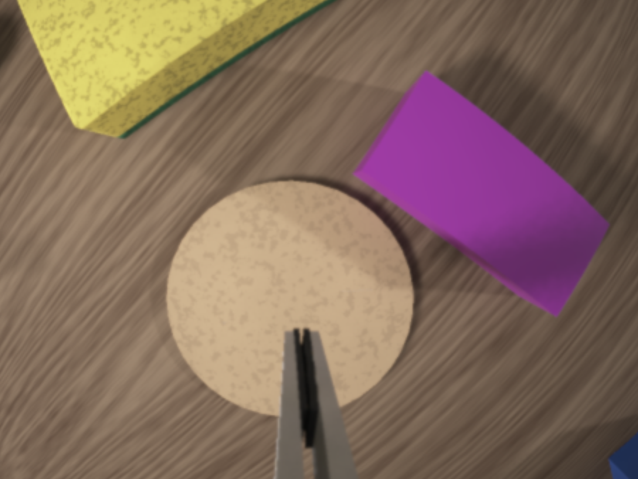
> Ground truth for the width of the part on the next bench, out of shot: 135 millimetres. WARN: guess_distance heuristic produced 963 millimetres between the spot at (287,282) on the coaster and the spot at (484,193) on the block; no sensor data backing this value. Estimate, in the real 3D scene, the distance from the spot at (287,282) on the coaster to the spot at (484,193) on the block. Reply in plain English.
Estimated: 80 millimetres.
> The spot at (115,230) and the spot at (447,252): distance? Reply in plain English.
The distance is about 139 millimetres.
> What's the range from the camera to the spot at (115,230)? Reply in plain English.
Estimated at 162 millimetres.
